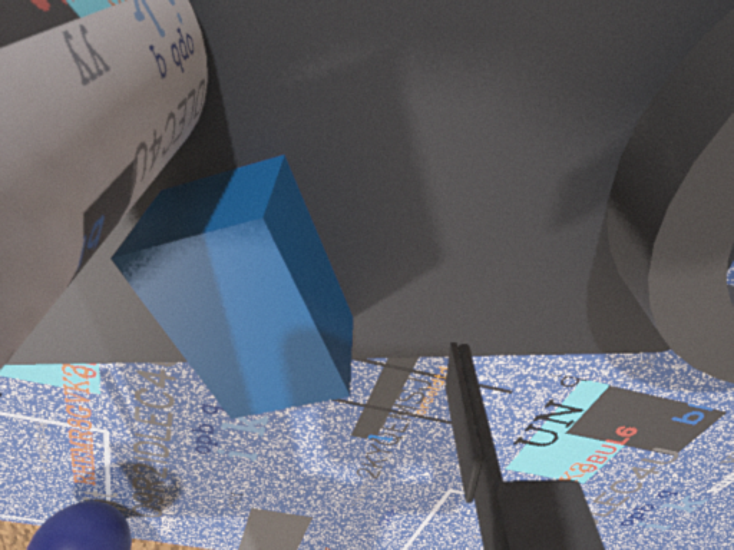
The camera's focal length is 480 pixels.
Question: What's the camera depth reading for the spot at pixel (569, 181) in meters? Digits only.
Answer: 0.122

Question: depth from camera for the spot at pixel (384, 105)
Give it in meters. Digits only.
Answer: 0.111

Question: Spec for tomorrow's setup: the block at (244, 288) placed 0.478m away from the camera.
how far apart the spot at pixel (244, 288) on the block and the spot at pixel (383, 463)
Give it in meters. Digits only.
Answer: 0.126

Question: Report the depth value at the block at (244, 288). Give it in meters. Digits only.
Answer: 0.104

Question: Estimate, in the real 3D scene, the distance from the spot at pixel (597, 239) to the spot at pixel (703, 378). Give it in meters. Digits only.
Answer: 0.079

